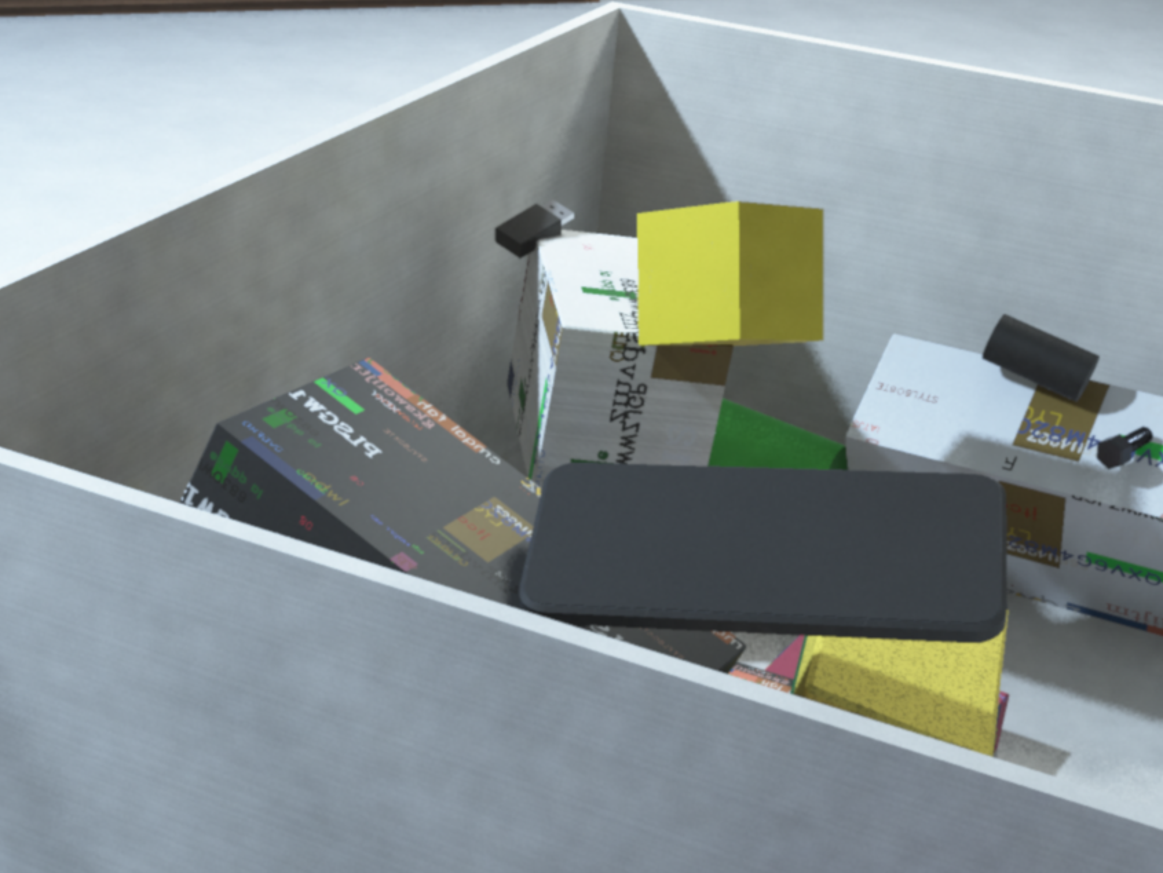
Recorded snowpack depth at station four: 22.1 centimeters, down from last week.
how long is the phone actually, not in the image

About 14.6 centimeters.

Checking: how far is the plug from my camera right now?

About 92.9 centimeters.

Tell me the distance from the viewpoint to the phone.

About 64.9 centimeters.

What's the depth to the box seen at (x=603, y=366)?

About 84.5 centimeters.

